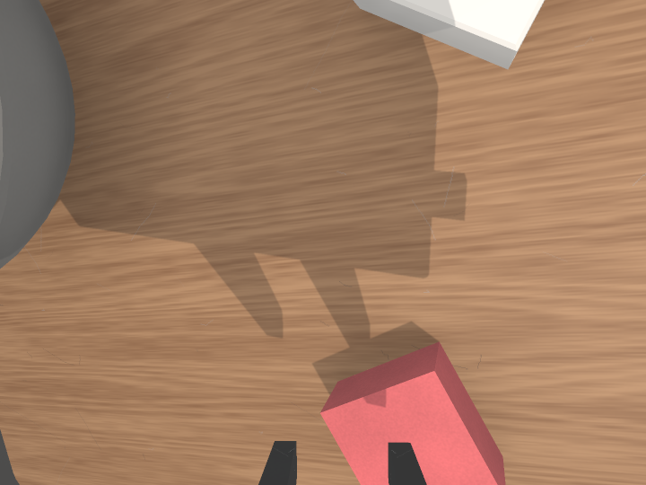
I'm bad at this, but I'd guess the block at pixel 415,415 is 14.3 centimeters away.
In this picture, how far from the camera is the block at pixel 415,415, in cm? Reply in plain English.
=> The depth of the block at pixel 415,415 is 12.8 centimeters.
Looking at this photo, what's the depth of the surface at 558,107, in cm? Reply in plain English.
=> The range from the camera to the surface at 558,107 is 11.8 centimeters.
